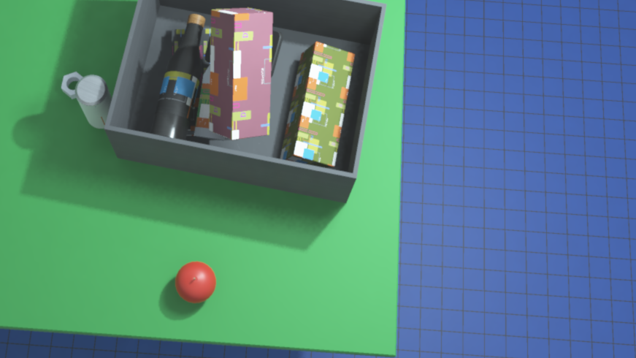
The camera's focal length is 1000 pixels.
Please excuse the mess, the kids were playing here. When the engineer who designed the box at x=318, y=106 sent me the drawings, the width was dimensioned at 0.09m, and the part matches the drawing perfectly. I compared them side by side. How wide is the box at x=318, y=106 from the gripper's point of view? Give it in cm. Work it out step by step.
True size = 9.0 cm, as given
So the width is 9.0 cm.
